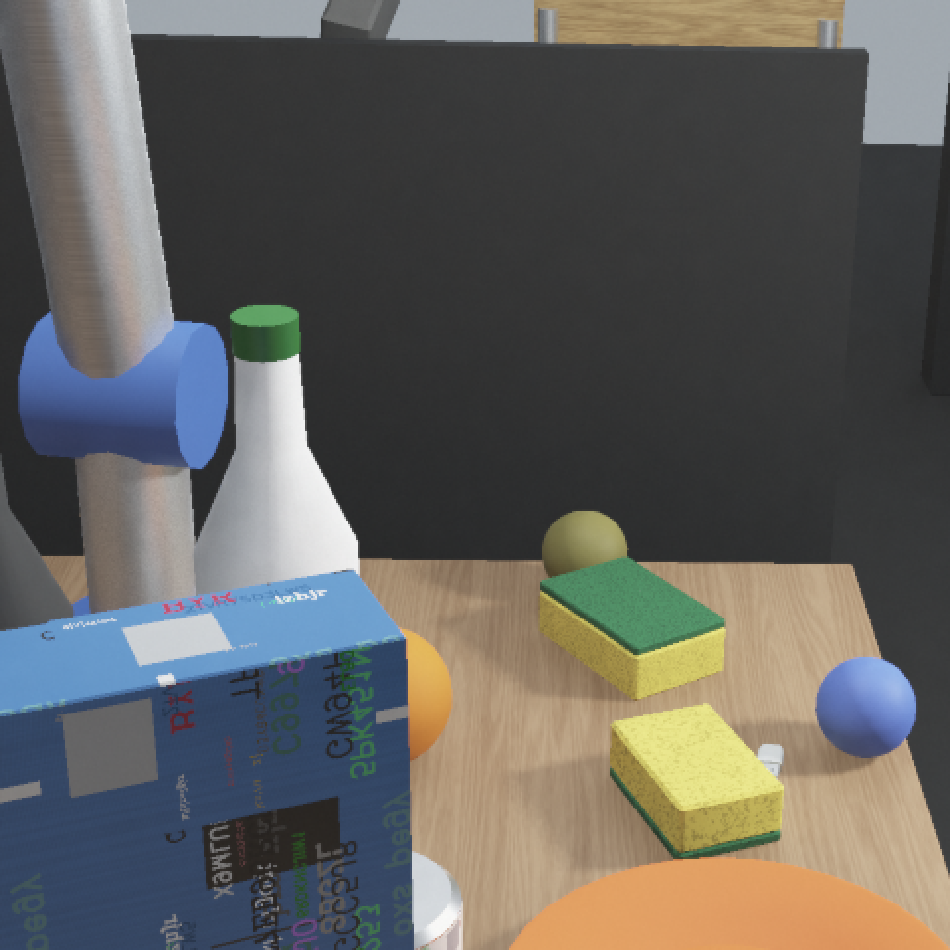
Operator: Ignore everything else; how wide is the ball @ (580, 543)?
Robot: 50 millimetres
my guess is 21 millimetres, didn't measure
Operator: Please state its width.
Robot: 50 millimetres
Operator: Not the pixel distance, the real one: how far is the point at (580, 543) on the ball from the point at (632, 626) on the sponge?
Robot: 101 millimetres
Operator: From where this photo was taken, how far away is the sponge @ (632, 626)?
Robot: 1150 millimetres
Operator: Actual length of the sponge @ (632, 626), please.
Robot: 117 millimetres
